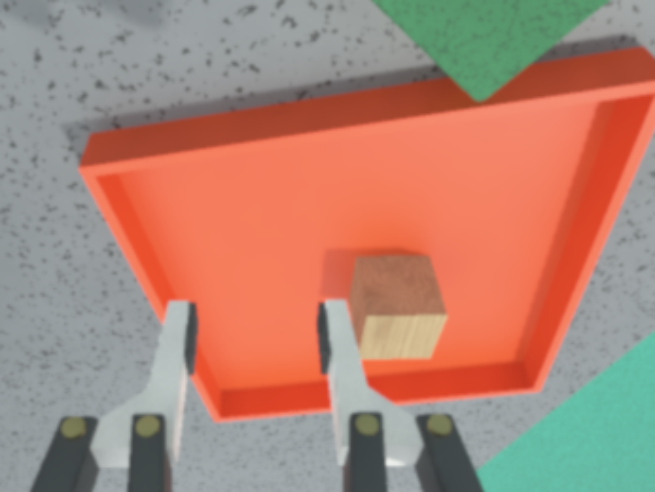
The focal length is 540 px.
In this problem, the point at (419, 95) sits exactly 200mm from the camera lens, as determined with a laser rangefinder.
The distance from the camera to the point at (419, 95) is 200mm.
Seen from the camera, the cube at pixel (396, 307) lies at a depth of 250mm.
